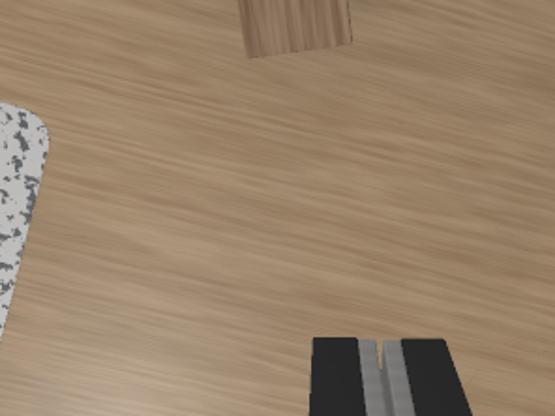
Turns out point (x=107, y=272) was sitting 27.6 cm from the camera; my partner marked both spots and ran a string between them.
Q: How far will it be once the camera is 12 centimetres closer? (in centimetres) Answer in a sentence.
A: Going by the figure you gave, it's 15.6 centimetres.
